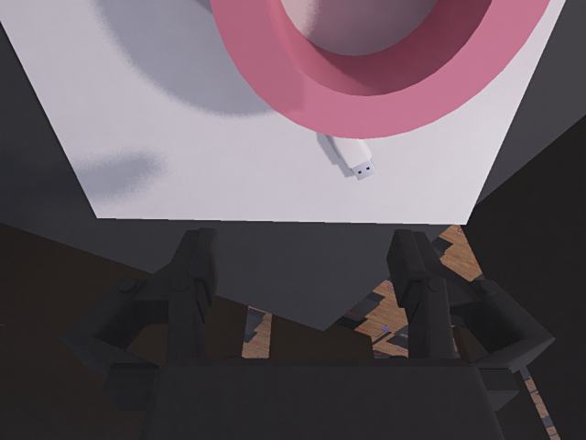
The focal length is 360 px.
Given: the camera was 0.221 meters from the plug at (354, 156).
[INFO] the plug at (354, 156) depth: 0.221 meters
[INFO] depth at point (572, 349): 0.513 meters
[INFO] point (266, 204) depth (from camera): 0.261 meters
